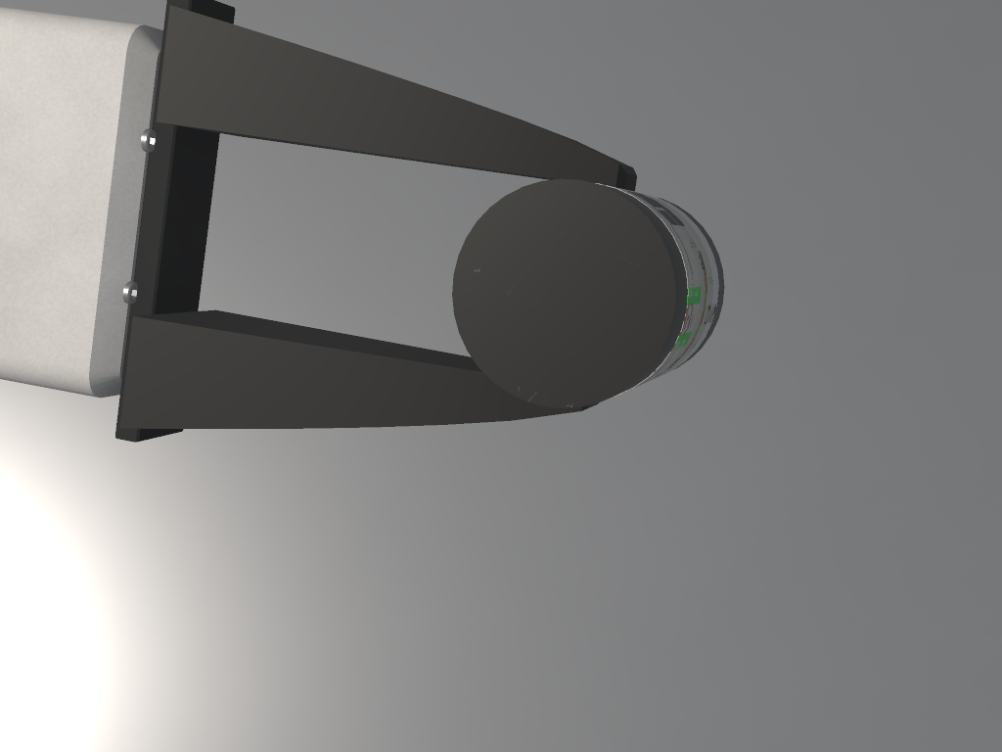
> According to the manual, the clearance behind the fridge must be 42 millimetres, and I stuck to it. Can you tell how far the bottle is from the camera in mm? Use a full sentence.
Measured from the camera, the bottle is 297 millimetres away.
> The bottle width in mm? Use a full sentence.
For the bottle, the width is 41 millimetres.
